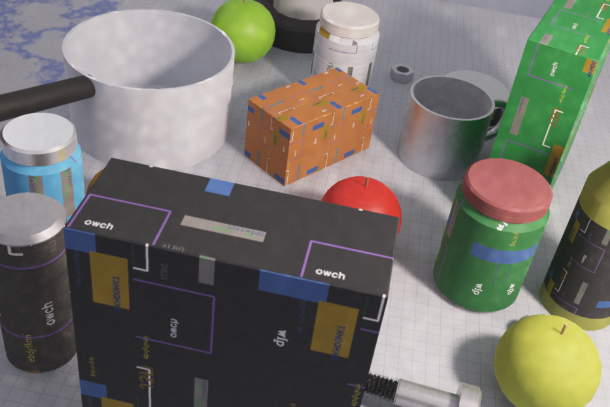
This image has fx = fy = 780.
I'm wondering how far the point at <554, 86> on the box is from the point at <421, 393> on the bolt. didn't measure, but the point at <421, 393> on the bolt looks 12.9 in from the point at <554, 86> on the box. 11.3 in
